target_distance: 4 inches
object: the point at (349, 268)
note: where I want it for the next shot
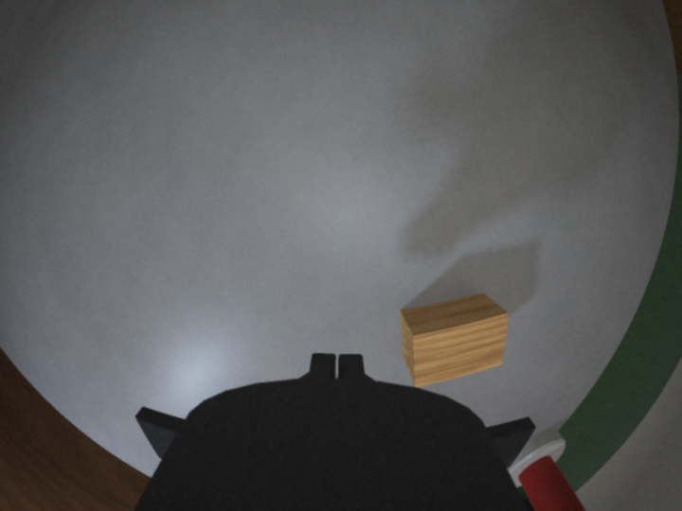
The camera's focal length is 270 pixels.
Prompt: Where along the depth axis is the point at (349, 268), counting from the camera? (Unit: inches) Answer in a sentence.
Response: The camera is separated from the point at (349, 268) by 6 inches.

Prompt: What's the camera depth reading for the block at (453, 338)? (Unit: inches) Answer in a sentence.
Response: The block at (453, 338) has a depth from the camera of 5 inches.

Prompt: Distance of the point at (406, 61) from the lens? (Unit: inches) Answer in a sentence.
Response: Seen from the camera, the point at (406, 61) lies at a depth of 5 inches.

